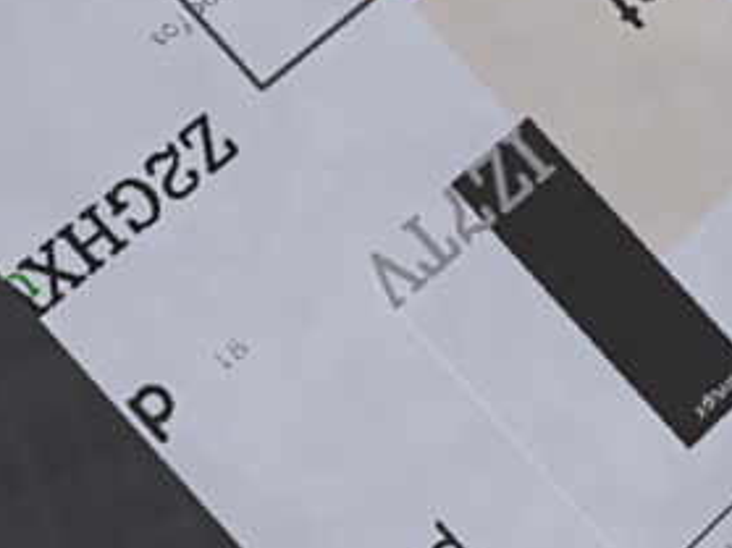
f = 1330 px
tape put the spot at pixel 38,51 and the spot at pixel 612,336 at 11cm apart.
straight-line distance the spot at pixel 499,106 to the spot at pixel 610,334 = 4.5cm.
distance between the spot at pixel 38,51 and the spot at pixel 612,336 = 11cm.
